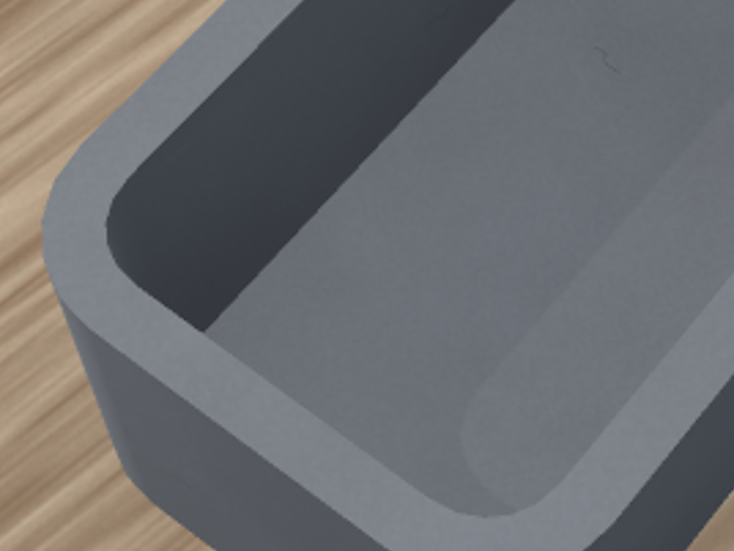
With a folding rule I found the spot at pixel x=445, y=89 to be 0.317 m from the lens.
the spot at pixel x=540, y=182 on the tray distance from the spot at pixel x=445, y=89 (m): 0.021
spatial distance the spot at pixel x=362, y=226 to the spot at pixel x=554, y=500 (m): 0.082
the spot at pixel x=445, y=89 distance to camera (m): 0.317
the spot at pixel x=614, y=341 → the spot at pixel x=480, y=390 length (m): 0.02
